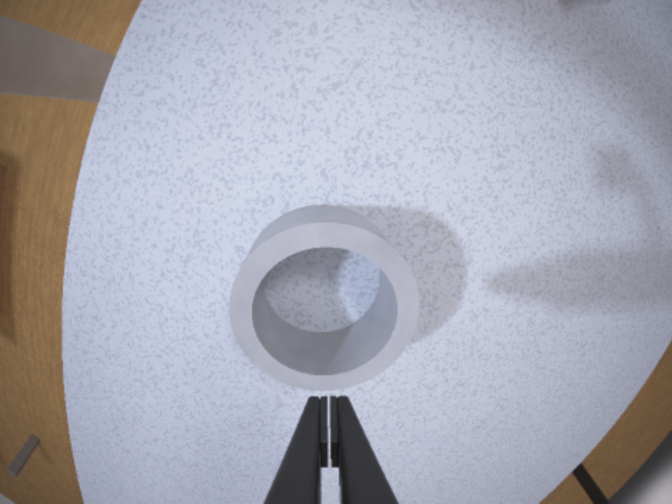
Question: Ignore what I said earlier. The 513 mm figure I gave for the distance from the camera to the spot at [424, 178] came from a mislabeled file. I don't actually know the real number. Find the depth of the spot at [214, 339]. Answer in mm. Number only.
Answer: 225

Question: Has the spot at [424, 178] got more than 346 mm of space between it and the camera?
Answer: no

